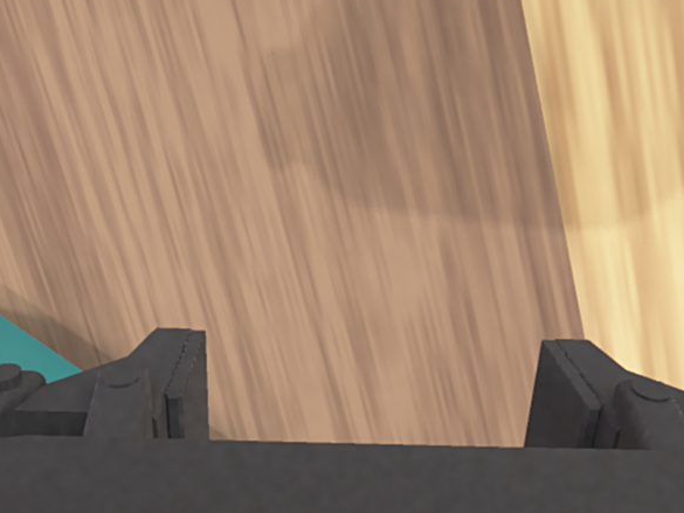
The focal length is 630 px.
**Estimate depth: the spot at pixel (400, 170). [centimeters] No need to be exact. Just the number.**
19

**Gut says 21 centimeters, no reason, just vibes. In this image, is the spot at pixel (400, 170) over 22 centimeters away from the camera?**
no

